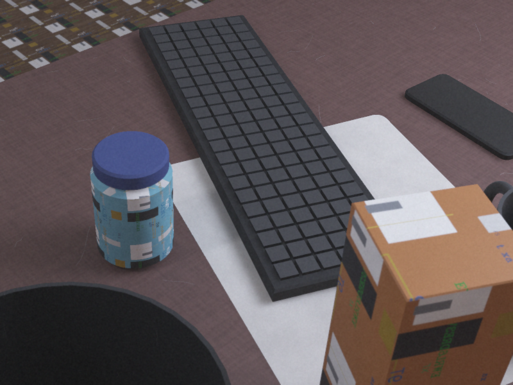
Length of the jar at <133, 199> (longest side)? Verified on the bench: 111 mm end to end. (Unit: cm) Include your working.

True size: about 11.1 cm, as given
Answer: 11.1 cm
